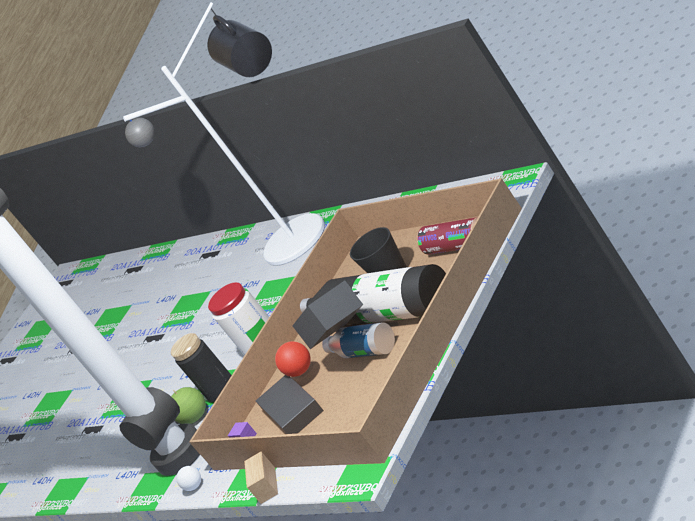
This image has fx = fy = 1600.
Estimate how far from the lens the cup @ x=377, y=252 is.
Depth: 2.89 m.
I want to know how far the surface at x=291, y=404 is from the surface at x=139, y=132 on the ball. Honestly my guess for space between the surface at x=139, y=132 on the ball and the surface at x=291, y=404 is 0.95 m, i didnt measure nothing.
Looks like 0.65 m.
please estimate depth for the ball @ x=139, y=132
Looks like 3.06 m.
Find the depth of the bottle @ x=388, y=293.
It's 2.77 m away.
